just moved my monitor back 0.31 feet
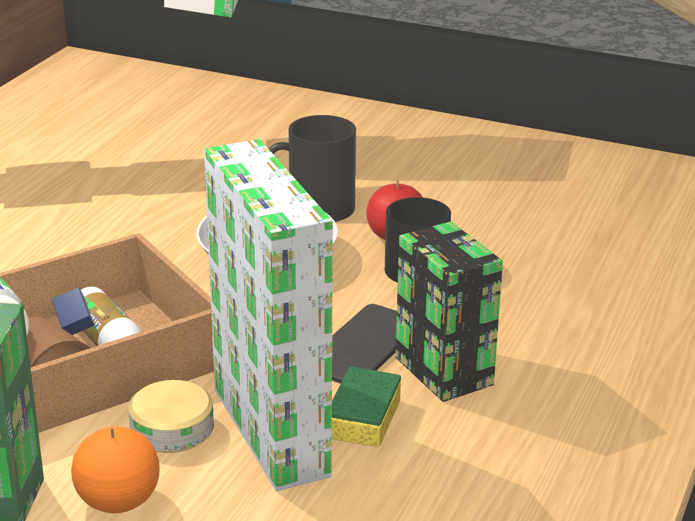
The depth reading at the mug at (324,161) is 5.9 feet.
